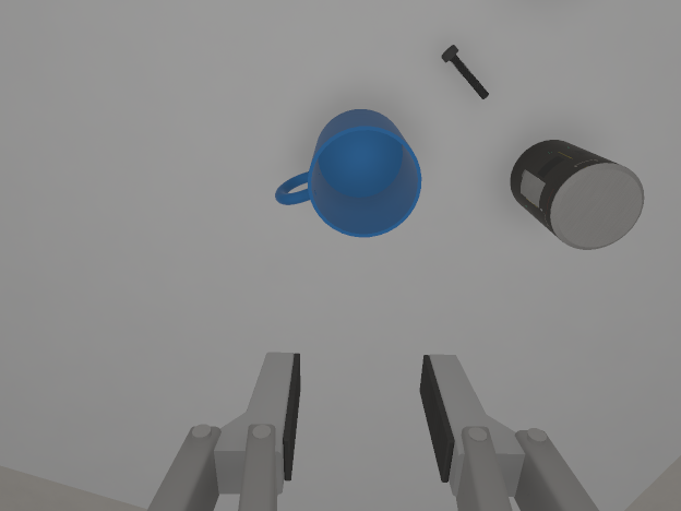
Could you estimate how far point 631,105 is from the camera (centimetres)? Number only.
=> 44.8
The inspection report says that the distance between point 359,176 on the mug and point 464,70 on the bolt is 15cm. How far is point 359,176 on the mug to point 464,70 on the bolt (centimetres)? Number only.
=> 15
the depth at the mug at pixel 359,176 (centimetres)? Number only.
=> 51.7
